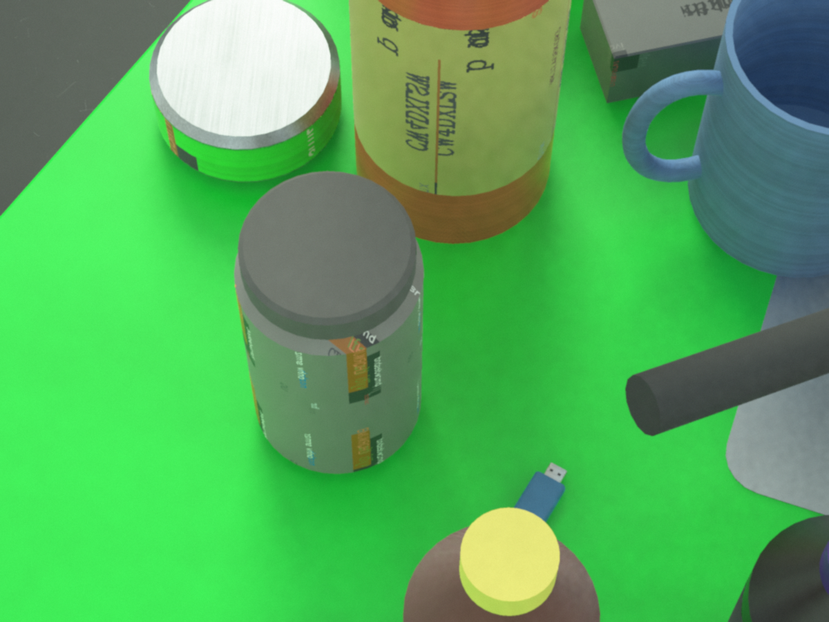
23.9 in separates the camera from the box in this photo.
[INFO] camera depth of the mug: 21.5 in
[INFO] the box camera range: 23.9 in
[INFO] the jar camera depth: 18.8 in
